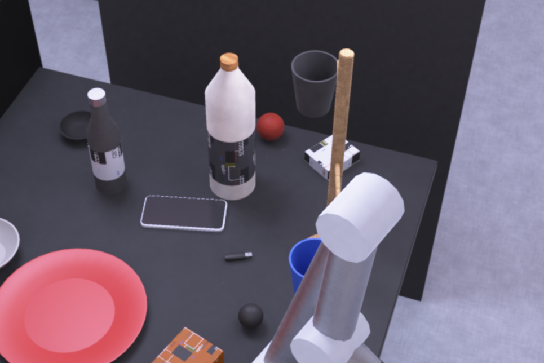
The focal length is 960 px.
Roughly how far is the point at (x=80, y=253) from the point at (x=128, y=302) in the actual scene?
0.14 m

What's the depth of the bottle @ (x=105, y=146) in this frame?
1.74 m

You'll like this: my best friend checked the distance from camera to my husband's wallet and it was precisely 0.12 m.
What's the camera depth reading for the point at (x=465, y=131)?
3.25 m

